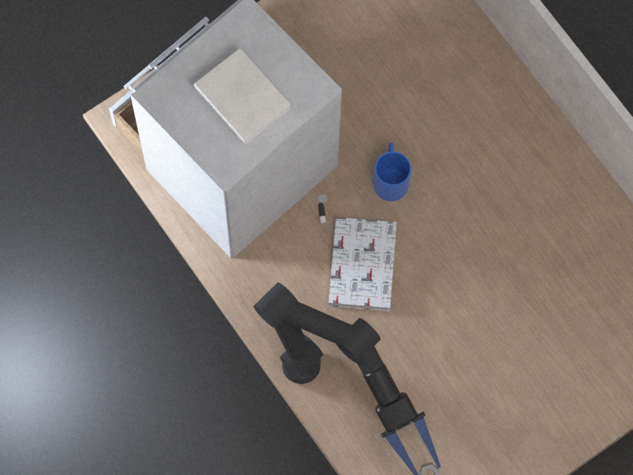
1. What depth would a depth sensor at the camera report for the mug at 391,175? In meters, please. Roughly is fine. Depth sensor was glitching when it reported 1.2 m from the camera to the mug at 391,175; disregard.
about 4.9 m
